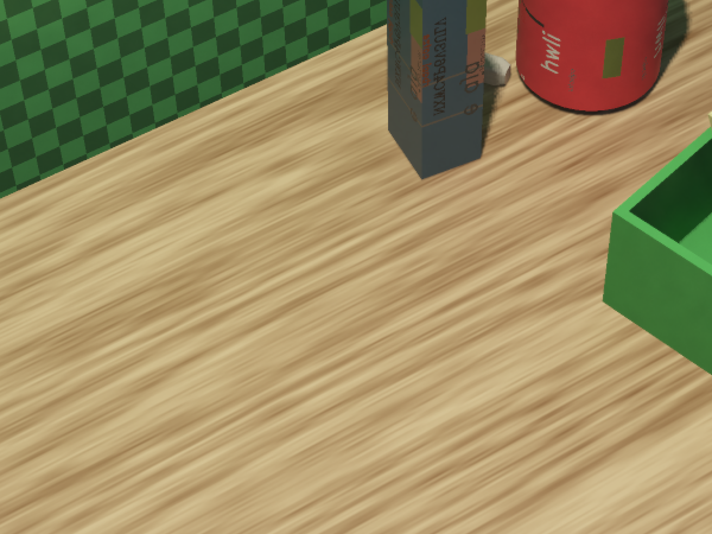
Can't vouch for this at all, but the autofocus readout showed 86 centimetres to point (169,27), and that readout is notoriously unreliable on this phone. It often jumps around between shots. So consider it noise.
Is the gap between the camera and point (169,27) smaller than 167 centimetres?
yes

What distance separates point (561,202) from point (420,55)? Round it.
Point (561,202) and point (420,55) are 13 centimetres apart.

